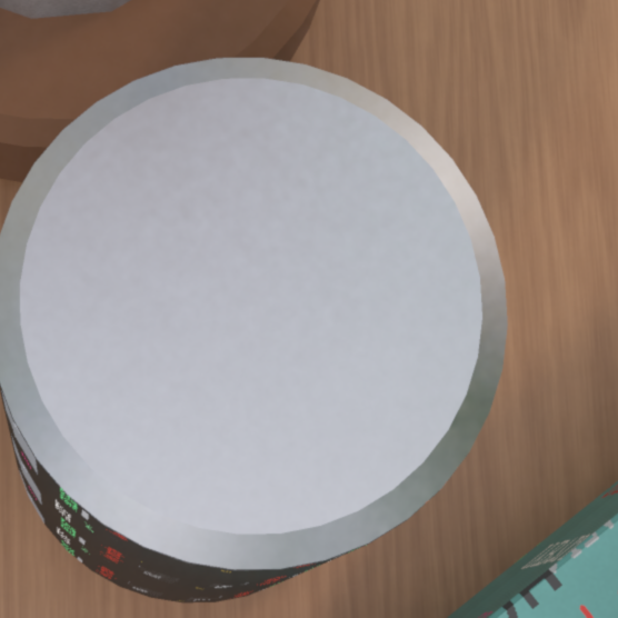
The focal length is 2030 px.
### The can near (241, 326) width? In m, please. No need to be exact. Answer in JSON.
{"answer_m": 0.07}

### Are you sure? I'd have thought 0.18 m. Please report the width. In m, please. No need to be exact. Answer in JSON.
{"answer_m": 0.07}

